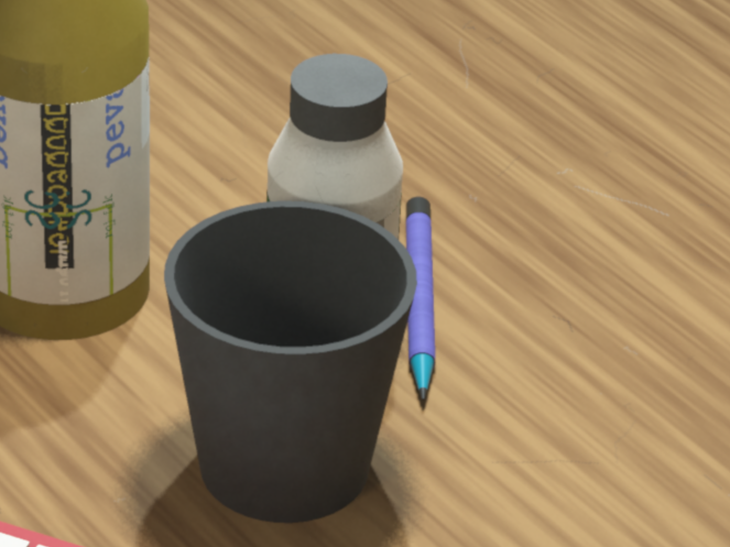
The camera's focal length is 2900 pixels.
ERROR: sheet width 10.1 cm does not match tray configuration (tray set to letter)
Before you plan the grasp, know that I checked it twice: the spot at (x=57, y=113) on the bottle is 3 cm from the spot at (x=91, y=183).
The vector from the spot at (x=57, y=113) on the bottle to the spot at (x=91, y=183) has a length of 3 cm.
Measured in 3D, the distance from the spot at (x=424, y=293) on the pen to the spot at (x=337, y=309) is 7.2 cm.
